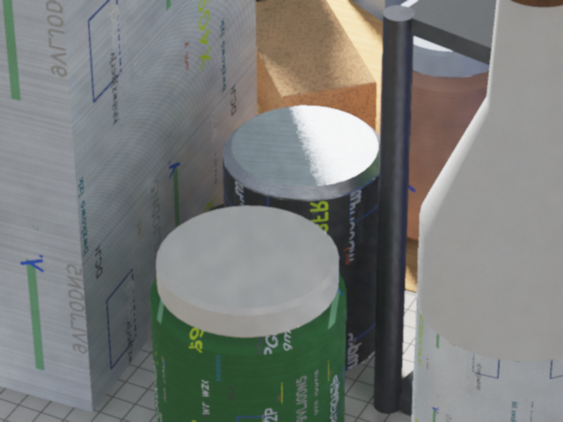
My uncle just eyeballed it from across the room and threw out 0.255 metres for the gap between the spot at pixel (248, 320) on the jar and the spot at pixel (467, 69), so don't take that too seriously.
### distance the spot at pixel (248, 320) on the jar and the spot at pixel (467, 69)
0.222 metres

